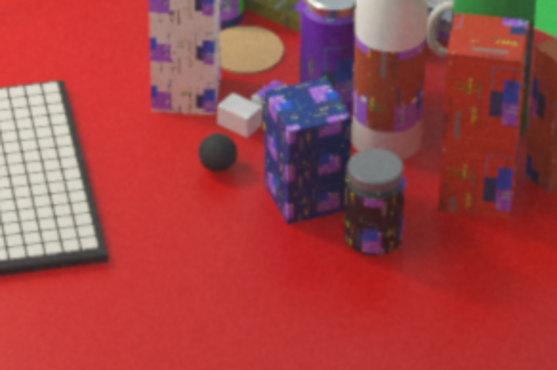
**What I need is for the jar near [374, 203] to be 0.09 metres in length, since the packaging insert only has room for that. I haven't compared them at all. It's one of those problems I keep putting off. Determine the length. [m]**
It measures roughly 0.11 metres.

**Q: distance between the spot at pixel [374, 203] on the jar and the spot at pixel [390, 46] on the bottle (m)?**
About 0.18 metres apart.

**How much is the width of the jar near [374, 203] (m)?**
About 0.06 metres.

